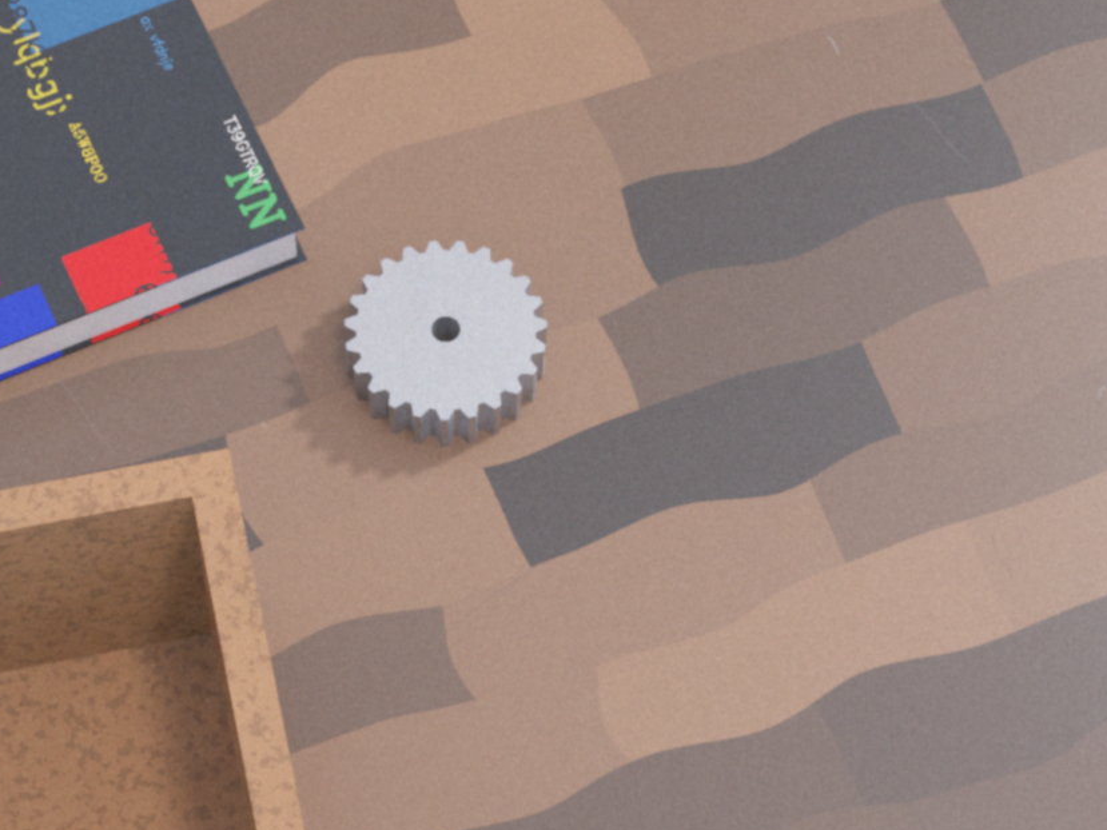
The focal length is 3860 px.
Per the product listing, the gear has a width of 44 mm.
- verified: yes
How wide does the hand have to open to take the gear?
44 mm
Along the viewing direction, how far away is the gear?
~854 mm
